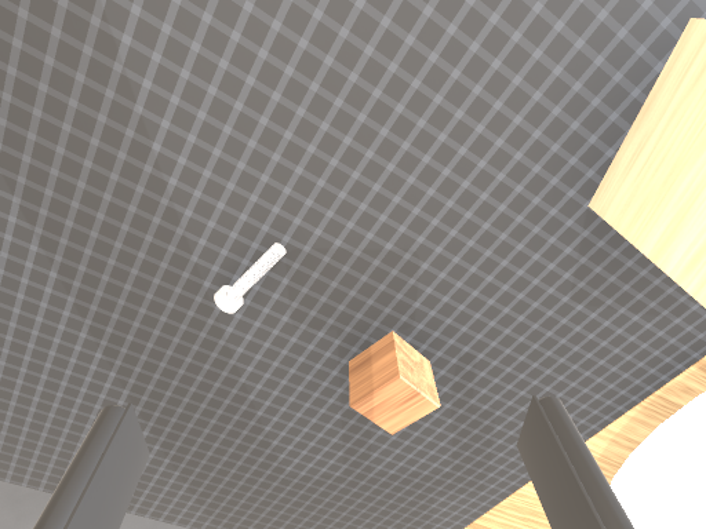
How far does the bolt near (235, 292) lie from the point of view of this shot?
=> 17.4 cm.
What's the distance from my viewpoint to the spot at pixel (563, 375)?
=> 21.8 cm.
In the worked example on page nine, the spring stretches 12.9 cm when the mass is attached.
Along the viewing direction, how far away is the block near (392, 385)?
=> 17.7 cm.
